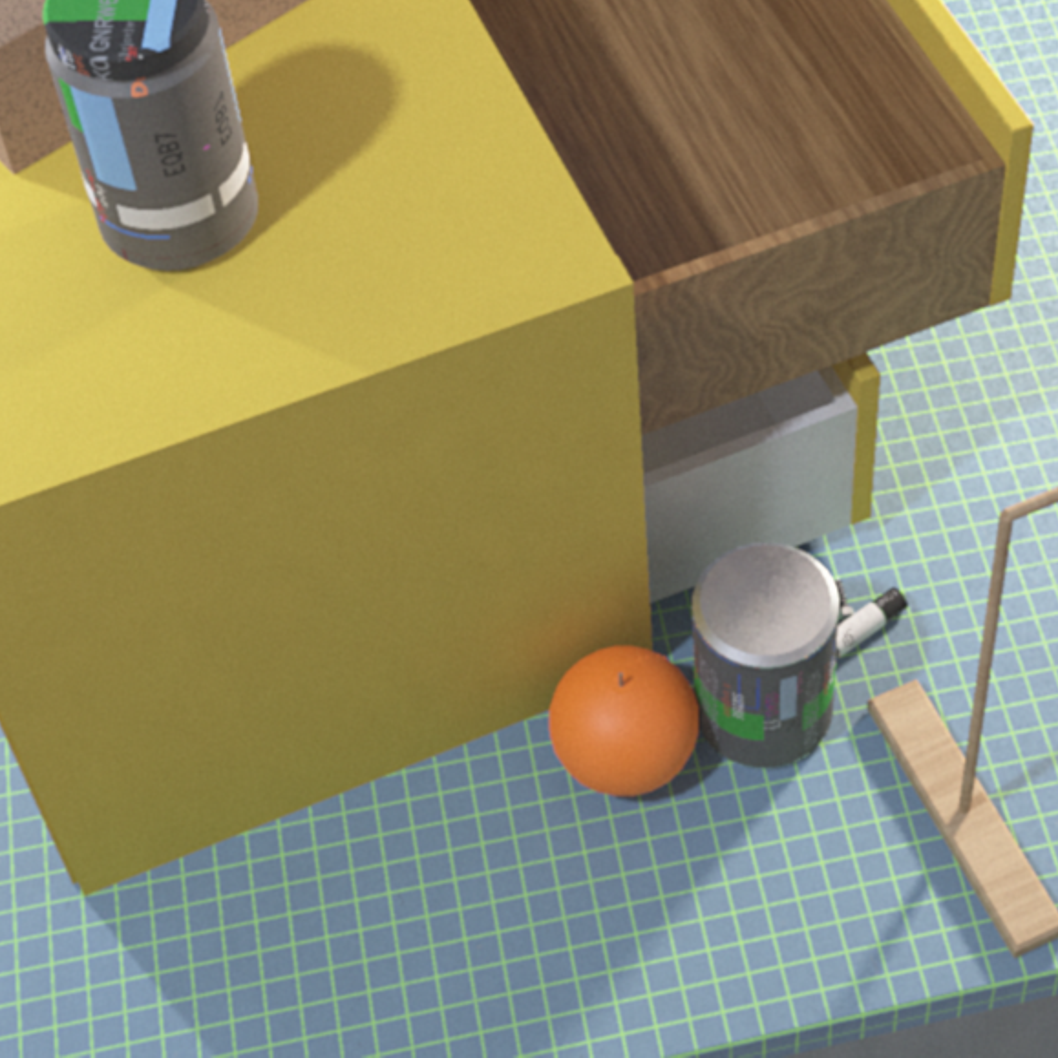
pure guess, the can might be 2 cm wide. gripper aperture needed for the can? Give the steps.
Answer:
Depth ≈ 123.7 cm
Edges: (695, 655), (835, 655)
Size in pixels = 835 − 695 = 140 px
Focal length ≈ 2470 px
True size = depth × size in pixels / focal length = 123.7 × 140 / 2470 = 7.0 cm
